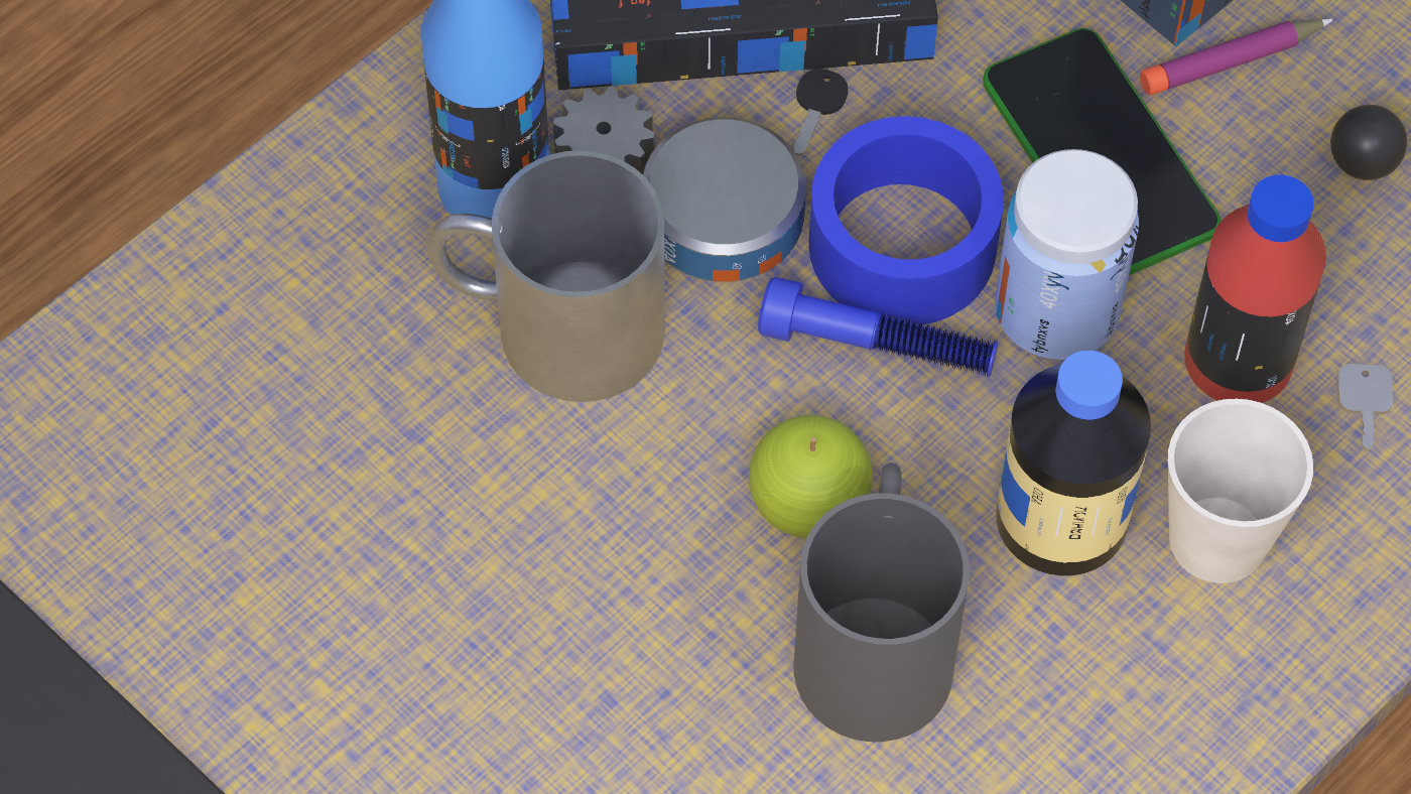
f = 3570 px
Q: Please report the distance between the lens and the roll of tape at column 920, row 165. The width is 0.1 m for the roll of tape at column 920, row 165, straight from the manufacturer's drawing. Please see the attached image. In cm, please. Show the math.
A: Actual span ≈ 10.0 cm (given)
Edge pixels: (811, 205), (998, 233)
Apparent span = sqrt((998 - 811)^2 + (233 - 205)^2) = 189 px
Distance = focal length * actual span / apparent span = 3570 * 10.0 / 189 = 188.9 cm
